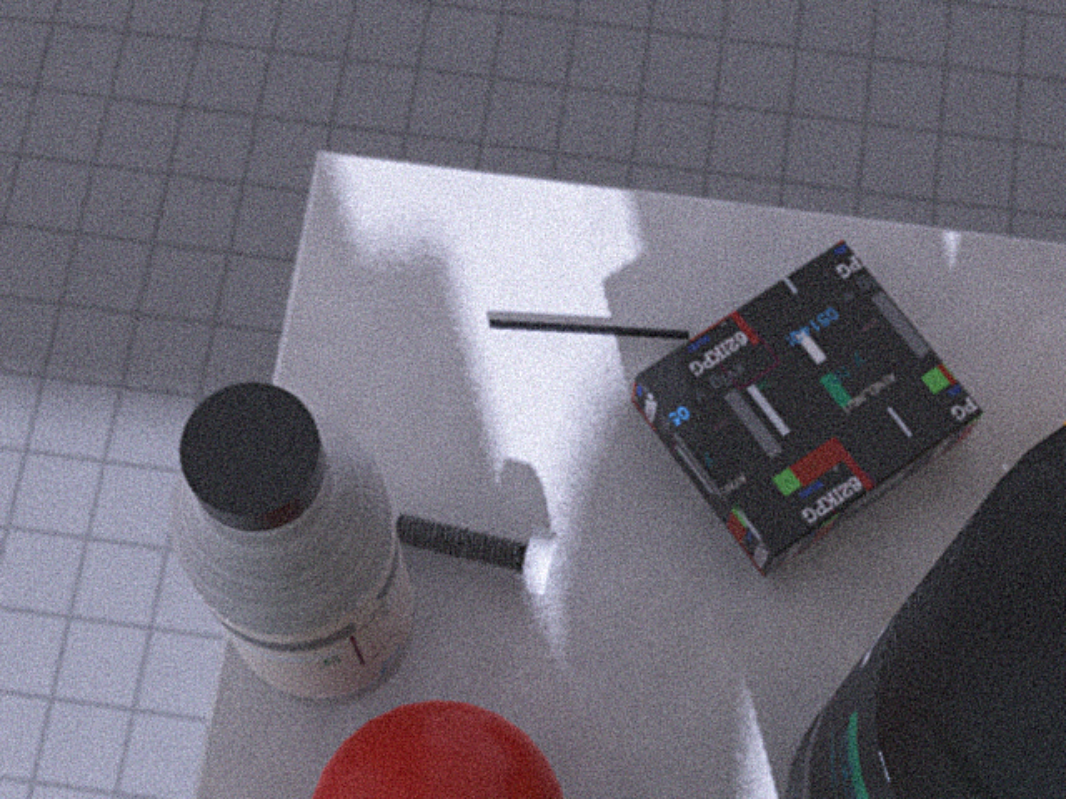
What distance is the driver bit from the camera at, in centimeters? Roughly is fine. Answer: 59 cm.
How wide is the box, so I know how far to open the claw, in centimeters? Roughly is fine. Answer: 8 cm.
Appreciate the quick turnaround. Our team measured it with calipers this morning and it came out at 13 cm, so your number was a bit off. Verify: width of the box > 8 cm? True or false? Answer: True.
